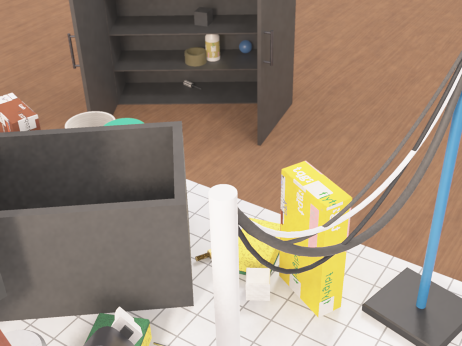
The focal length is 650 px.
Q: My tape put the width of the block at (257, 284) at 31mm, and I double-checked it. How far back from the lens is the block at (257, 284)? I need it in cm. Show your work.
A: Real size = 3.1 cm (as stated)
Edges: (246, 284), (269, 284)
Size in the image = 269 - 246 = 23 px
Depth = focal length * real size / size in the image = 650 * 3.1 / 23 = 87.6 cm
